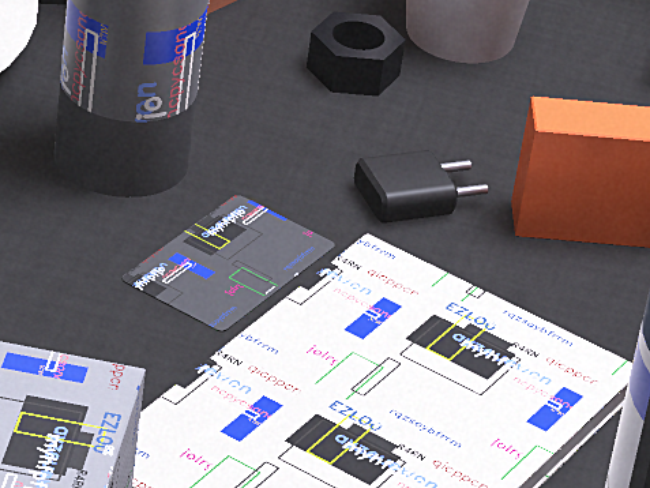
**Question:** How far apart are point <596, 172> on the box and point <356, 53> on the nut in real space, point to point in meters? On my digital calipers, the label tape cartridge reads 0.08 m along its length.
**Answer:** 0.15 m

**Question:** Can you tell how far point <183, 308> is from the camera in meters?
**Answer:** 1.38 m

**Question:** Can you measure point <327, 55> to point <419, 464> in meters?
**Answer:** 0.29 m

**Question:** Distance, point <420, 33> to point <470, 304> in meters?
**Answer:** 0.22 m

